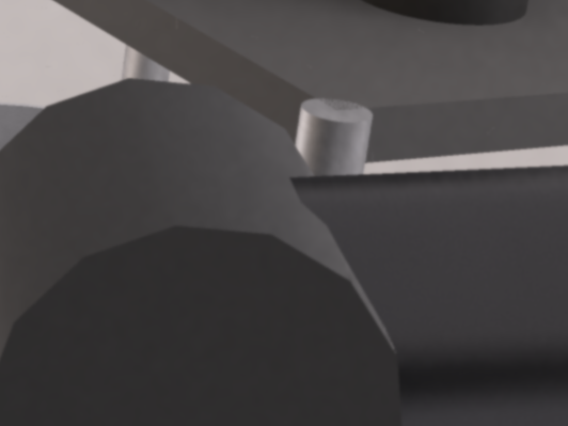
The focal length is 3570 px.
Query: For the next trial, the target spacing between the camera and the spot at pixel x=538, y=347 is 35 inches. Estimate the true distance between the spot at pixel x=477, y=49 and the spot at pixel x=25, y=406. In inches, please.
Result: Measured in 3D, the distance from the spot at pixel x=477, y=49 to the spot at pixel x=25, y=406 is 12.5 inches.
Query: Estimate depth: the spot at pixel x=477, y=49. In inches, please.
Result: Relative to the camera, the spot at pixel x=477, y=49 sits at a depth of 44.5 inches.
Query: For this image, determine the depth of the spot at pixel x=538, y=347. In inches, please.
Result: The camera is separated from the spot at pixel x=538, y=347 by 34.8 inches.
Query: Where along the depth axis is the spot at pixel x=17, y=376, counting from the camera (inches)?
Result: The range from the camera to the spot at pixel x=17, y=376 is 33.5 inches.
